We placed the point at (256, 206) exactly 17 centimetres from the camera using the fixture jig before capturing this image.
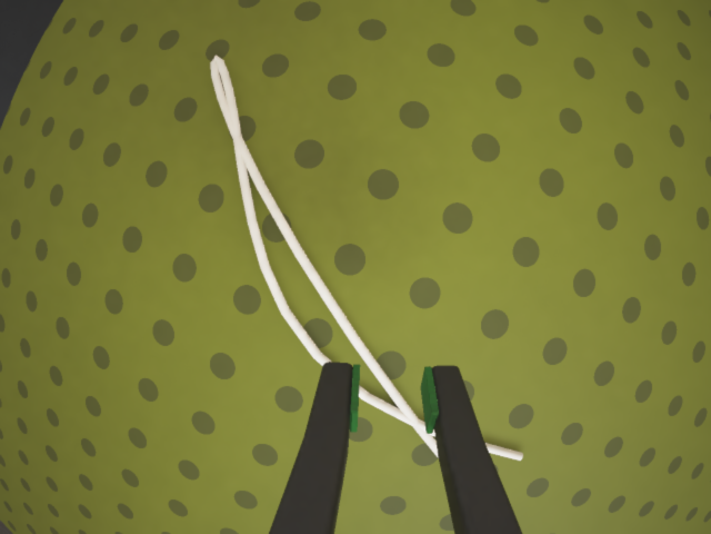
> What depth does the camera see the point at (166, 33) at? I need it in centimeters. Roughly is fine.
17 centimetres from the camera.
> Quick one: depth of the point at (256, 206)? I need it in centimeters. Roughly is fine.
Using the given value, 17 centimetres.
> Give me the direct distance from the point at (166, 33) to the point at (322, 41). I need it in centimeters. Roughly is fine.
I get 10 centimetres.
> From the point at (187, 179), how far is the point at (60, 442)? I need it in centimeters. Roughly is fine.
Straight line: 22 centimetres.
